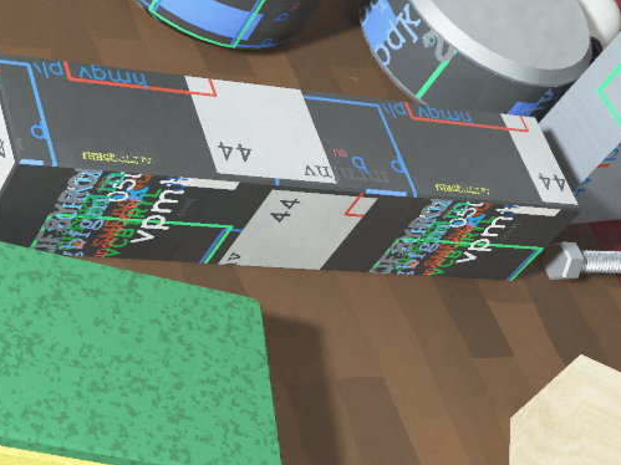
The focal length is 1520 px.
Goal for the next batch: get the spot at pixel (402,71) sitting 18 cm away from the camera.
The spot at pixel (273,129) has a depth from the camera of 46 cm.
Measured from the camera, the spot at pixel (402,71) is 56 cm away.
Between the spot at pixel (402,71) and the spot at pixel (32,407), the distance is 25 cm.
